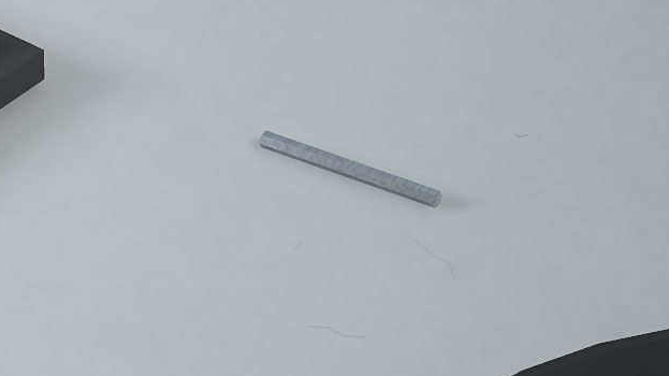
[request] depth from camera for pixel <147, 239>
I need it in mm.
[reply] 775
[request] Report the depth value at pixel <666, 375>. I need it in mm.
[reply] 678
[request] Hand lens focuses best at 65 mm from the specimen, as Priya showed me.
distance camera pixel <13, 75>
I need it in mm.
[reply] 816
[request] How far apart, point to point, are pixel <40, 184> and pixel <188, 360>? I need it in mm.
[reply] 84
